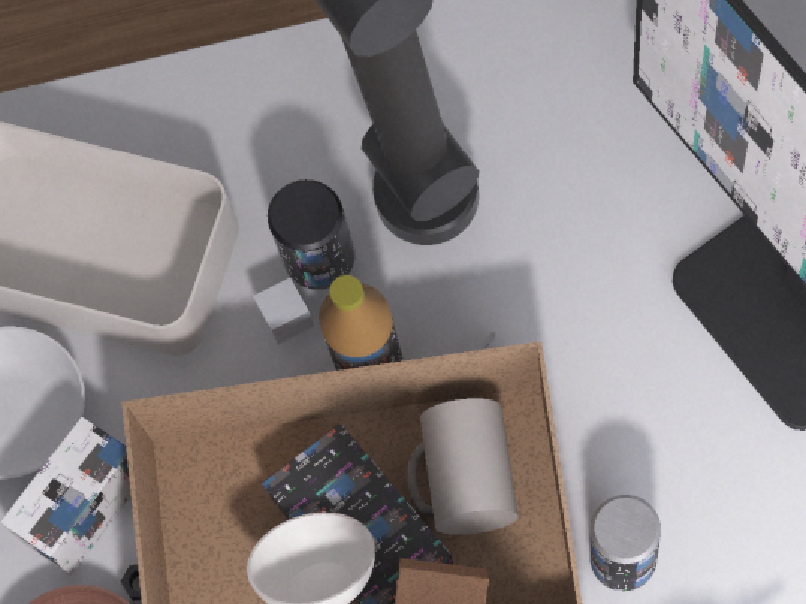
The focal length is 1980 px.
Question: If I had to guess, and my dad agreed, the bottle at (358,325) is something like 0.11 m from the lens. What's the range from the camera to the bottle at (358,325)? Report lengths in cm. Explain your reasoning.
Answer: Real size ≈ 6.4 cm
Edges: (323, 331), (389, 313)
Size in the image = √((389 − 323)² + (331 − 313)²) = 68 px
Distance = focal length × real size ÷ size in the image = 1980 × 6.4 ÷ 68 = 186.4 cm
